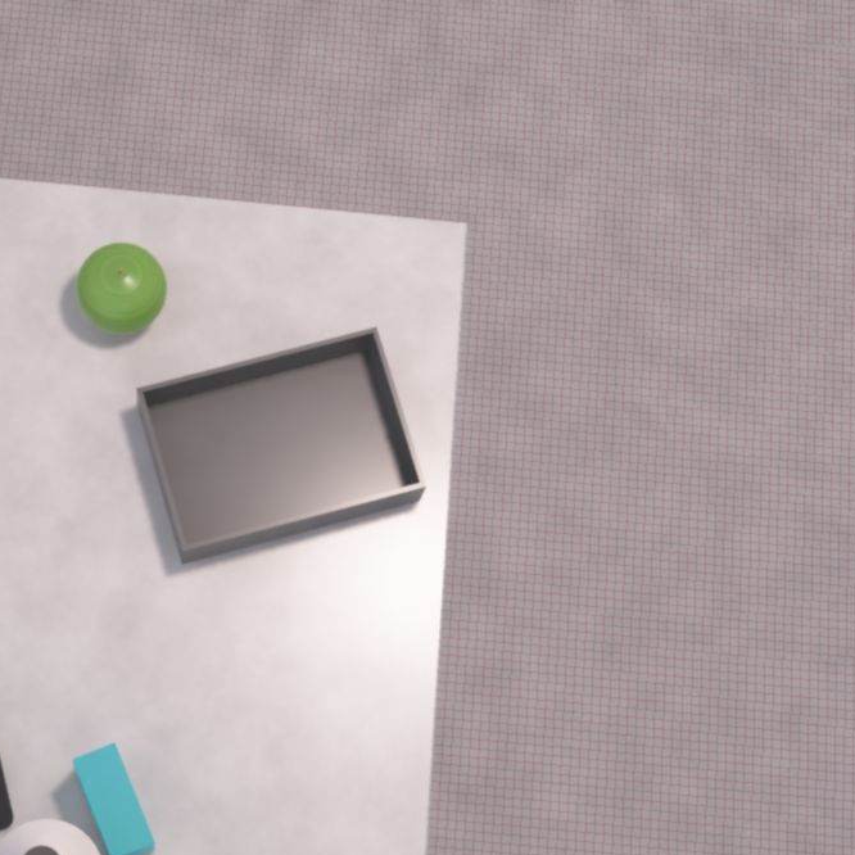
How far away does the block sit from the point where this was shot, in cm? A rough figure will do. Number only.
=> 192
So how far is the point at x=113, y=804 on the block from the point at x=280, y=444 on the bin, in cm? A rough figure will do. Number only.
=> 37
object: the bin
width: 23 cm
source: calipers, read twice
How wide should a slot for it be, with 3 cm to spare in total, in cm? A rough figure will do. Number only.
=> 26
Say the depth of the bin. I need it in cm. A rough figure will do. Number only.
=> 209
